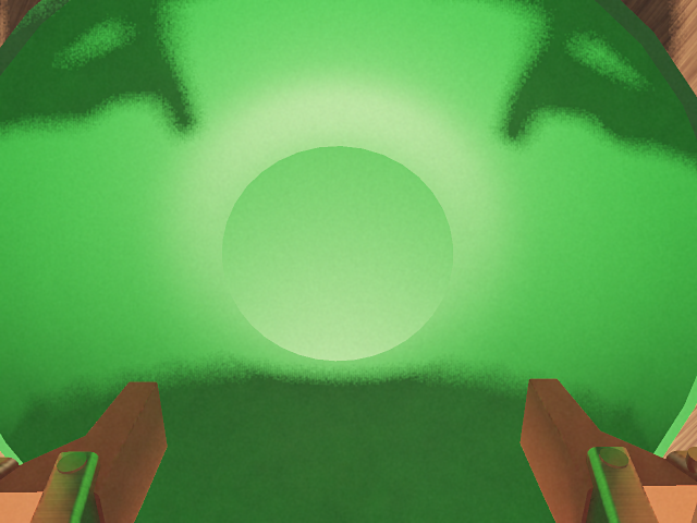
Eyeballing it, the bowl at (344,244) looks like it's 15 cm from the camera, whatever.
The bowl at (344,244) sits 18 cm from the camera.
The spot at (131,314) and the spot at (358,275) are 7 cm apart.
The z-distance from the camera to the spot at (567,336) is 17 cm.
